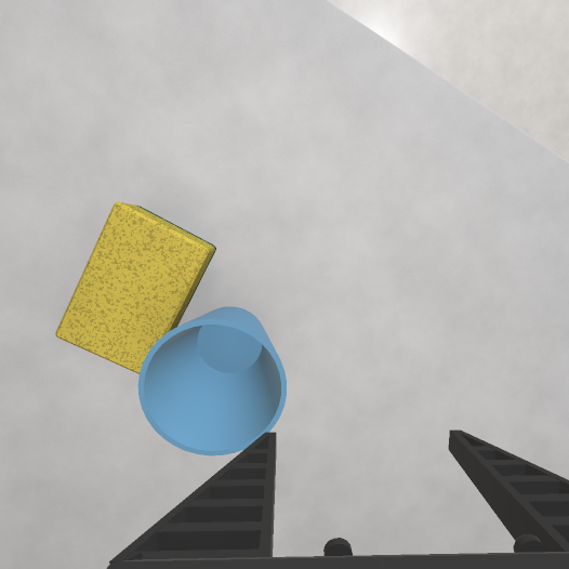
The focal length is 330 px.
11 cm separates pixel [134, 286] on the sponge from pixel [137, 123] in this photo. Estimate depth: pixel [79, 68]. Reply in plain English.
Depth: 22 cm.
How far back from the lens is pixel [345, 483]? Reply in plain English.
That's 28 cm.
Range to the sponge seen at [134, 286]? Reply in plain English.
The camera is 21 cm from the sponge seen at [134, 286].
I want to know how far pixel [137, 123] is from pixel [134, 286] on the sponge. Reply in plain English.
11 cm, going by the figure you gave.
